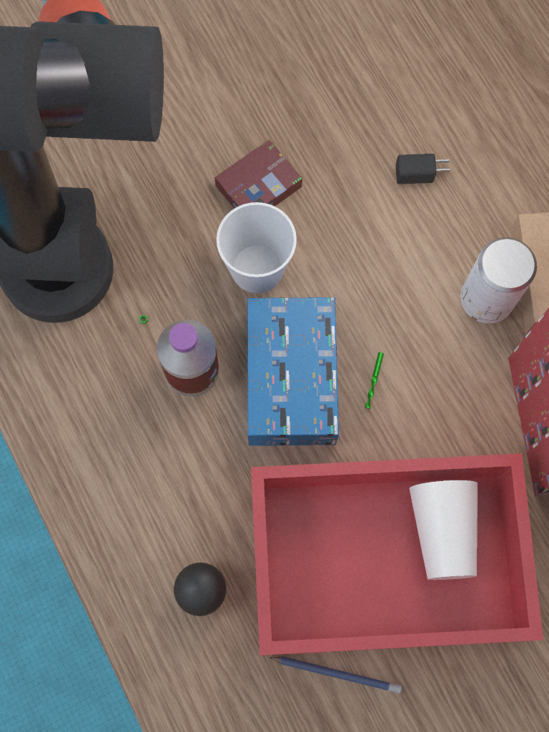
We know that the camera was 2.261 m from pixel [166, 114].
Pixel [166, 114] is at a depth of 2.261 m.
